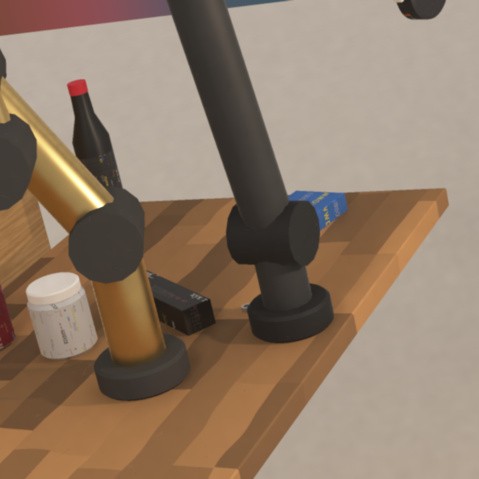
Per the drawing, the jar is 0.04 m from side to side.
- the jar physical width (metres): 0.04
